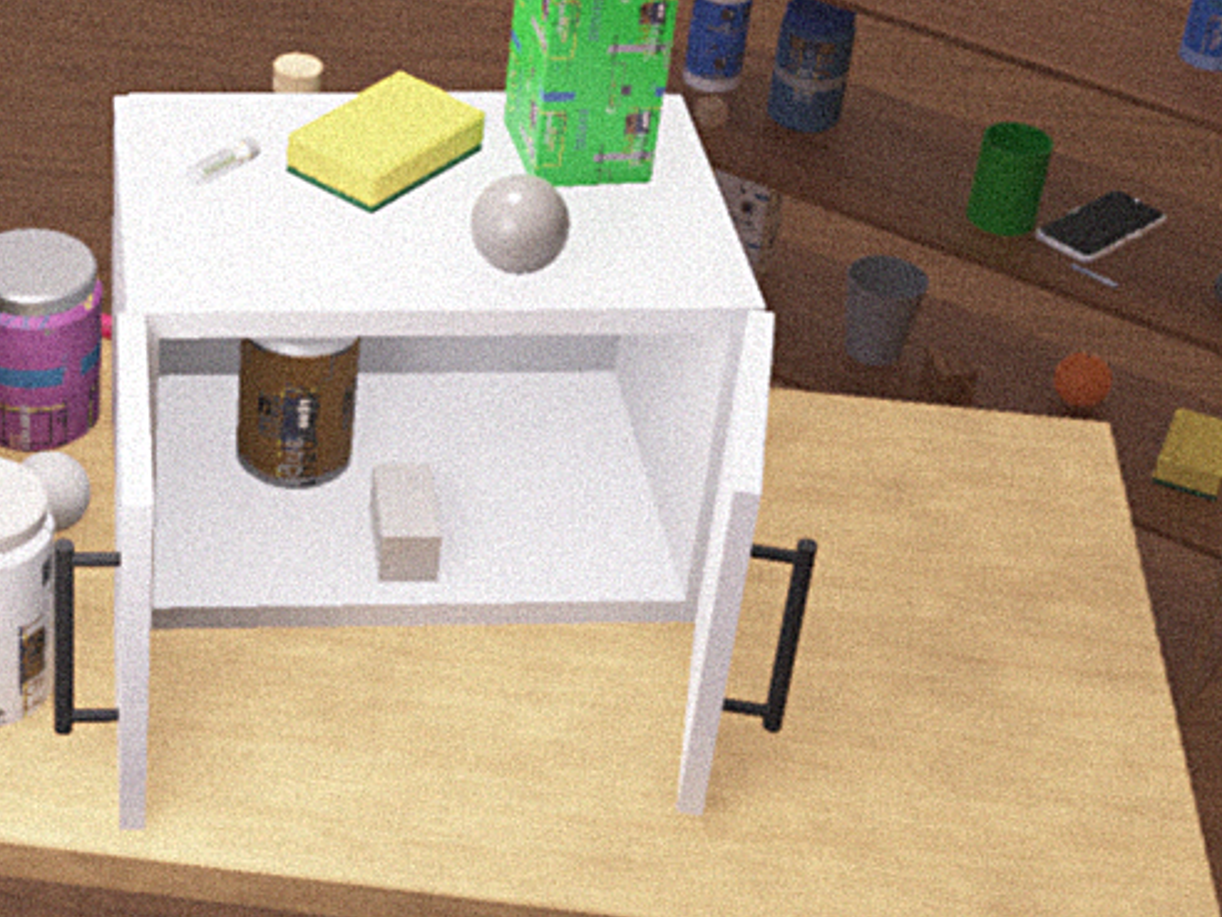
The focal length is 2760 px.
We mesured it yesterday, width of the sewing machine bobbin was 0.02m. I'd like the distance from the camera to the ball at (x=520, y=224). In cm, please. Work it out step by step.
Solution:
True size: about 5.5 cm
Edge pixels: (470, 224), (570, 224)
Apparent size = 570 - 470 = 100 px
Distance from the camera = focal length * true size / apparent size = 2760 * 5.5 / 100 = 151.8 cm
